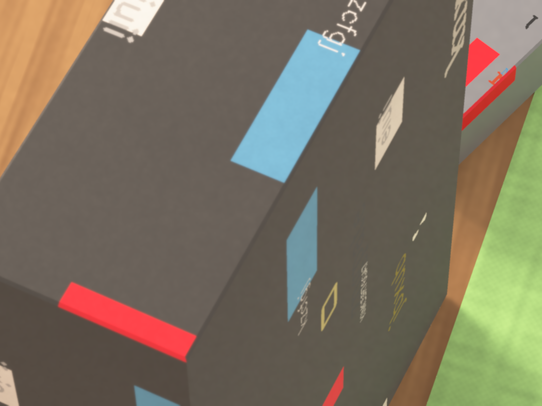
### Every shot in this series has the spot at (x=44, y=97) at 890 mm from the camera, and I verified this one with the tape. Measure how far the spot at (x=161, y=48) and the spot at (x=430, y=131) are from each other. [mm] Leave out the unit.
128

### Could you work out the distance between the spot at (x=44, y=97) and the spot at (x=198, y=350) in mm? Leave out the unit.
321

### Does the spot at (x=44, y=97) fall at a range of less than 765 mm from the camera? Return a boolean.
false

